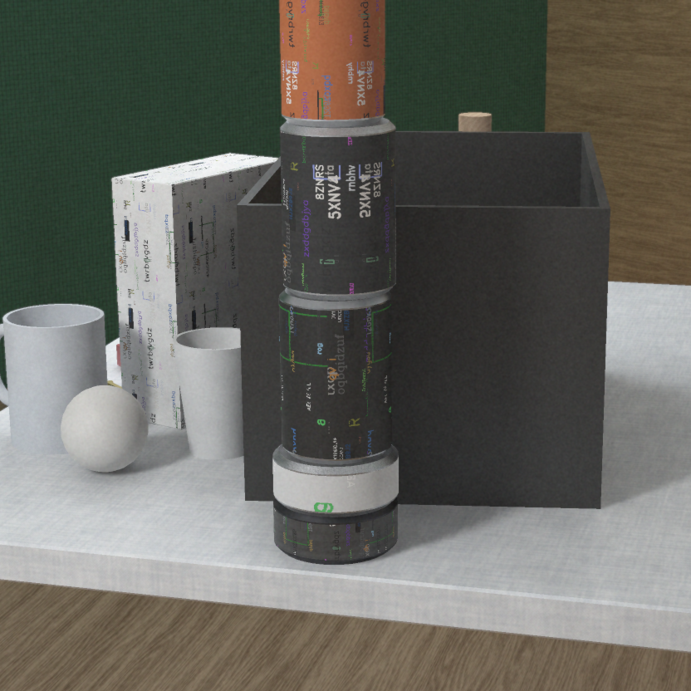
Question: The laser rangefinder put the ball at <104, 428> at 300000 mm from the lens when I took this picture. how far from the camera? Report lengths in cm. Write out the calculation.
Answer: 300000 mm can't be right, so I'll go by the picture.
True size ≈ 6.6 cm
Opposite edges: (73, 398), (135, 459)
Size in the image = √((135 − 73)² + (459 − 398)²) = 87 px
Focal length ≈ 1710 px
Depth = focal length × true size ÷ size in the image = 1710 × 6.6 ÷ 87 = 129.7 cm
